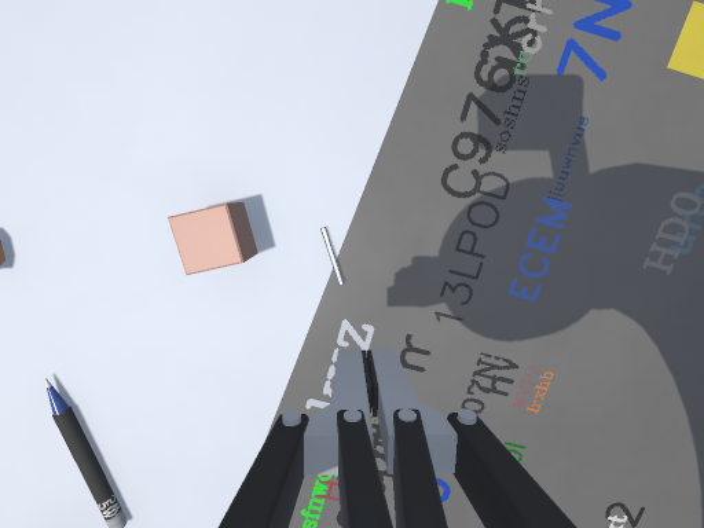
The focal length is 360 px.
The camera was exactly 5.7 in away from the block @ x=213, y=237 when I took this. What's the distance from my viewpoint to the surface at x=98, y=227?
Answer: Depth: 6.6 in.
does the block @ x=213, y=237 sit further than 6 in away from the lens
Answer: No.
